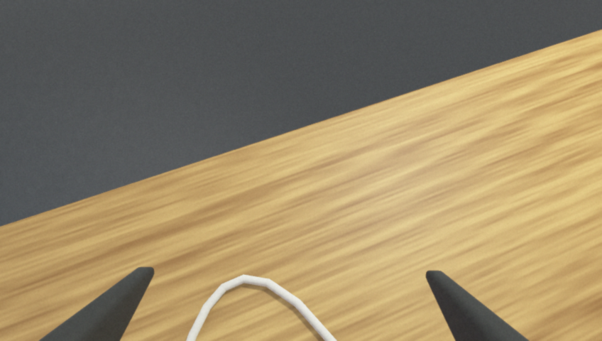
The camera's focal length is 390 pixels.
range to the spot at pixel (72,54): 130.6 centimeters
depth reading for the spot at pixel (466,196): 27.5 centimeters
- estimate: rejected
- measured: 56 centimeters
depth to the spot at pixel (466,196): 56 centimeters
